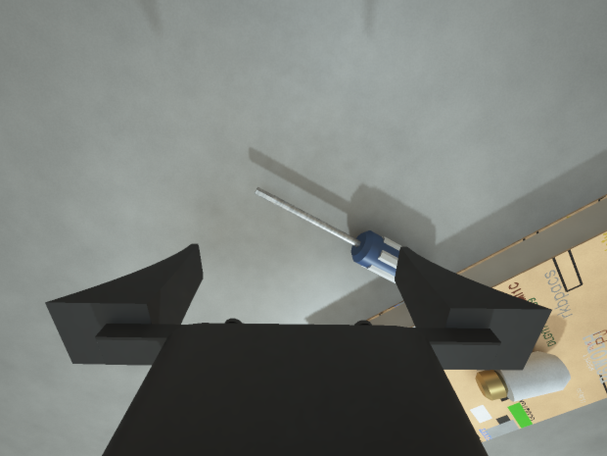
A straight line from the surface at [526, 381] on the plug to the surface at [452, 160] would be 14.3 cm long.
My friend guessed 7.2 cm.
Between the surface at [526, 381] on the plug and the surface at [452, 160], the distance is 14.3 cm.
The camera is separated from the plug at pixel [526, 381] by 17.7 cm.
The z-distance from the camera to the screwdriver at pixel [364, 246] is 16.4 cm.
